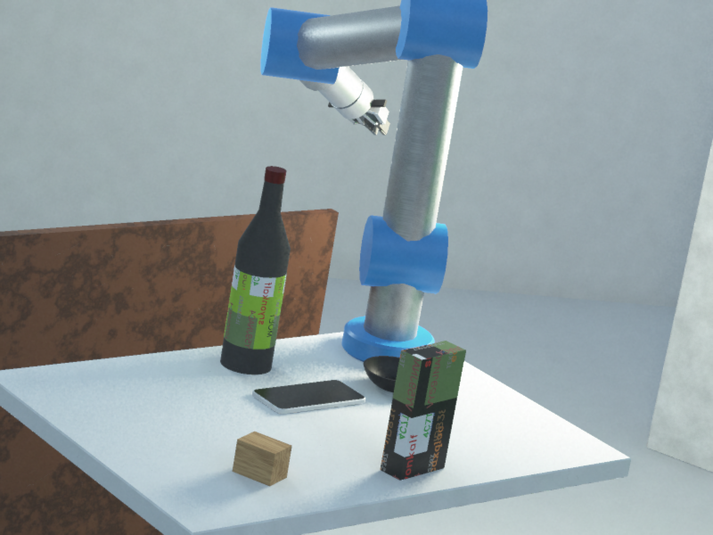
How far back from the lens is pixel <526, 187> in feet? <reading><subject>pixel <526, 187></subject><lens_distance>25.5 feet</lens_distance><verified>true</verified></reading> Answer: 25.5 feet
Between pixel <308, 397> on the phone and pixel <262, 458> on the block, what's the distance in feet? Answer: about 1.3 feet
